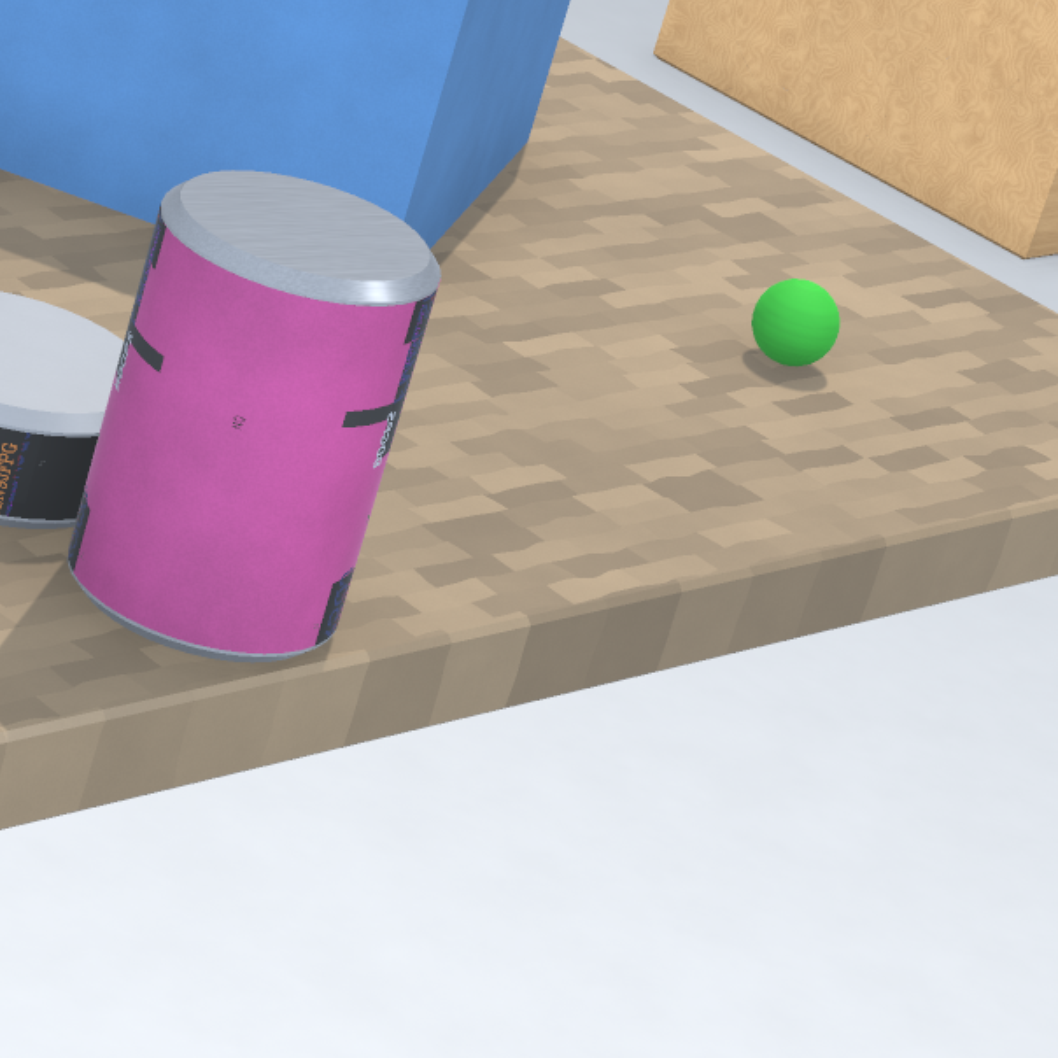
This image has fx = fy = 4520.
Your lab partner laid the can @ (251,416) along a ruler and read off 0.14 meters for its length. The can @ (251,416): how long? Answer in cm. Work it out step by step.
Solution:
Real span = 14.0 cm (given)
No estimate is needed, so the answer is 14.0 cm.
